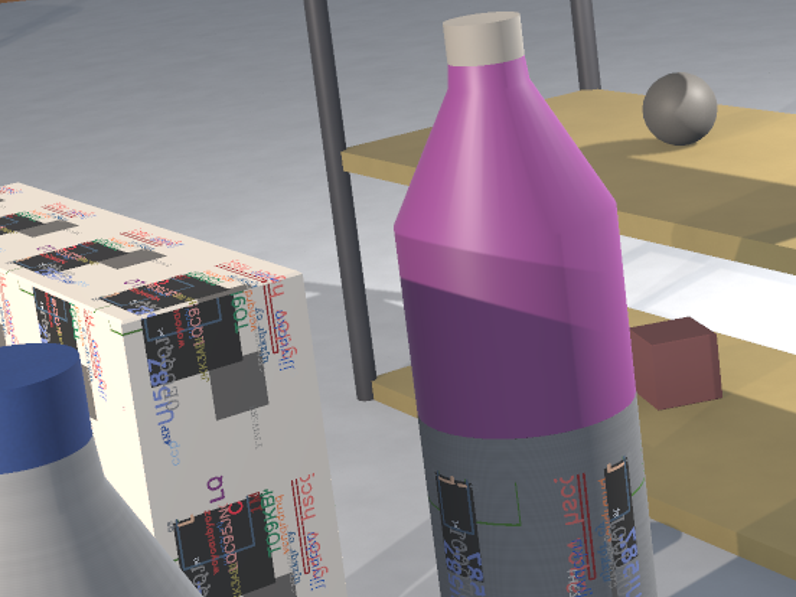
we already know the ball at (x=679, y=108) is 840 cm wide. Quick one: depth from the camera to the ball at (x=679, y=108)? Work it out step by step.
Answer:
840 cm can't be right, so I'll go by the picture.
Physical span: about 4.2 cm
Opposite edges: (653, 134), (705, 82)
Span in the image = sqrt((705 - 653)^2 + (134 - 82)^2) = 74 px
Focal length: about 1910 px
Depth = focal length * physical span / span in the image = 1910 * 4.2 / 74 = 108.4 cm
